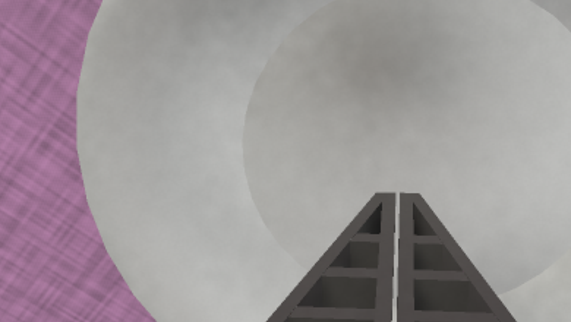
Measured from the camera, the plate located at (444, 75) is 16.7 centimetres away.
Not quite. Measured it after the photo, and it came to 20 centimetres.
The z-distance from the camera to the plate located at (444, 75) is 20 centimetres.
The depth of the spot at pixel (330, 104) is 20.9 centimetres.
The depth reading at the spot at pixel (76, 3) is 21.2 centimetres.
